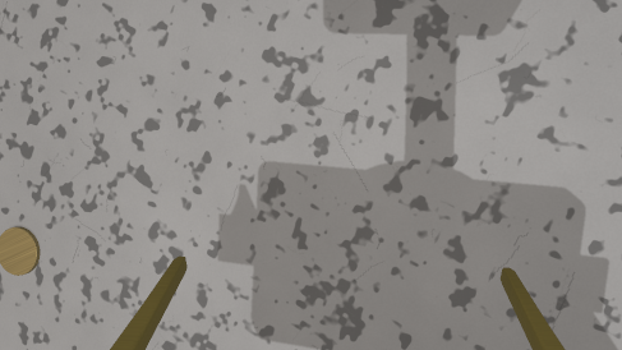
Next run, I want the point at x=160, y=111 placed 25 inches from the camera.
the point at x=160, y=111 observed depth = 6.8 inches
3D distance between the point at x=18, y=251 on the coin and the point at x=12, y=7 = 4.2 inches
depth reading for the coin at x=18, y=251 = 7.6 inches
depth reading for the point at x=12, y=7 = 7.4 inches
